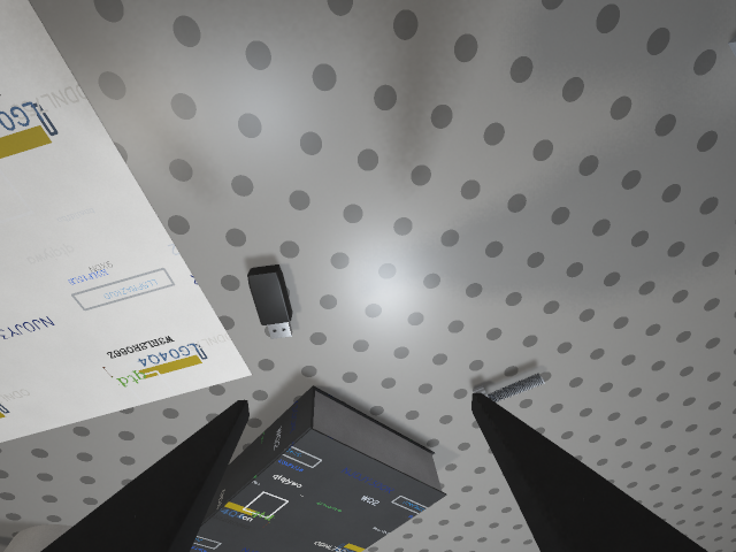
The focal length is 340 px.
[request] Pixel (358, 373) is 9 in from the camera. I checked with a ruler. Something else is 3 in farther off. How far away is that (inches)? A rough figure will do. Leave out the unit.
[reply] 12
